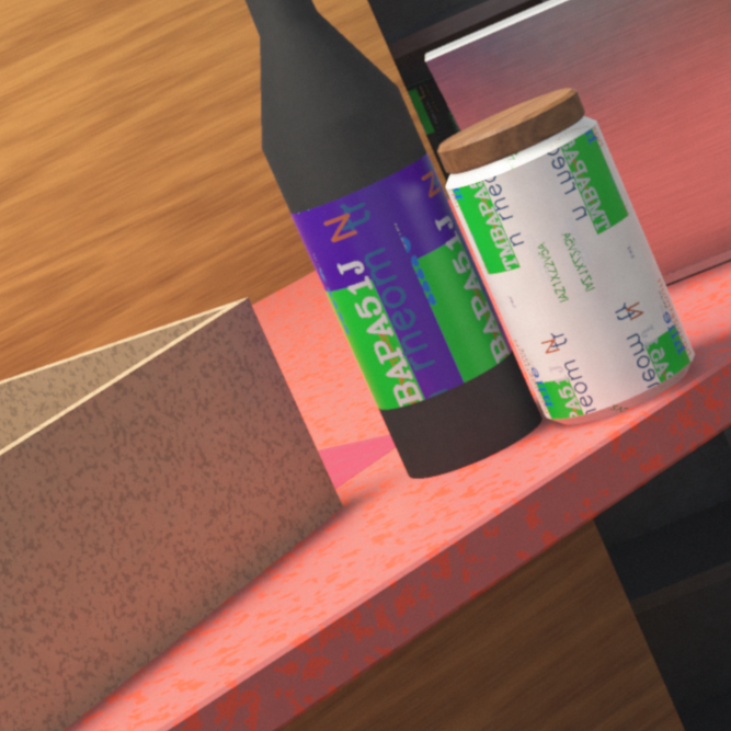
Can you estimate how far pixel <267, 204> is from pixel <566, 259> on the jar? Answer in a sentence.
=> The vector from pixel <566, 259> on the jar to pixel <267, 204> has a length of 41.4 inches.
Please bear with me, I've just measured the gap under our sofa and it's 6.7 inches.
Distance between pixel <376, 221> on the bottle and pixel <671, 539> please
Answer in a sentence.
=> The segment joining pixel <376, 221> on the bottle and pixel <671, 539> has a length of 63.6 inches.
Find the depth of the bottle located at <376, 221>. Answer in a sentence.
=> The z-distance from the camera to the bottle located at <376, 221> is 47.7 inches.
